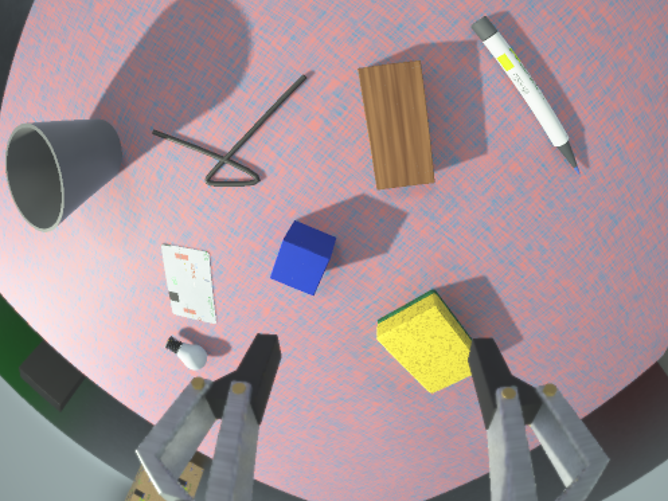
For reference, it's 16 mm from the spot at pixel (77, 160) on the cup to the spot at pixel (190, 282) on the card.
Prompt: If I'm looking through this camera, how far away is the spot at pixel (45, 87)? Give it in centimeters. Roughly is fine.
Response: The spot at pixel (45, 87) sits about 25 cm away.

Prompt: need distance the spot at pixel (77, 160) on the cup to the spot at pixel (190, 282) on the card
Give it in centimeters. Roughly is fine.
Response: Roughly 16 cm. The 16 mm figure must have the wrong number or unit.

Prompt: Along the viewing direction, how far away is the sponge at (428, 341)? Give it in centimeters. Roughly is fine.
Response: Looks like 29 cm.

